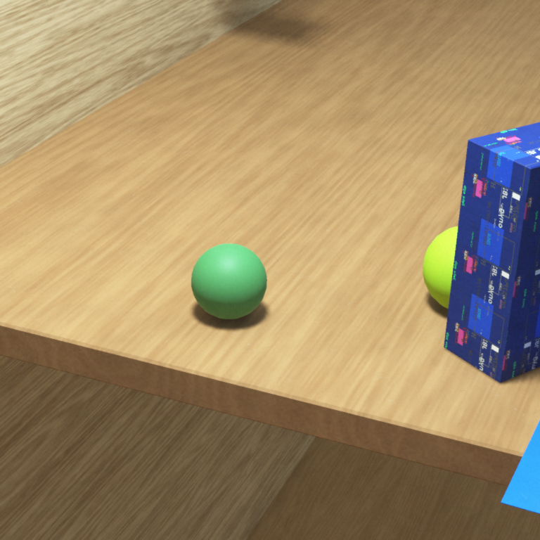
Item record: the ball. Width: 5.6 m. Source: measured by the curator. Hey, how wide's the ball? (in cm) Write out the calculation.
5.6 m can't be right, so I'll go by the picture.
Depth ≈ 95.2 cm
Edge pixels: (191, 281), (266, 281)
Size in pixels = 266 - 191 = 75 px
Focal length ≈ 1270 px
Physical size = depth · size in pixels / focal length = 95.2 · 75 / 1270 = 5.6 cm
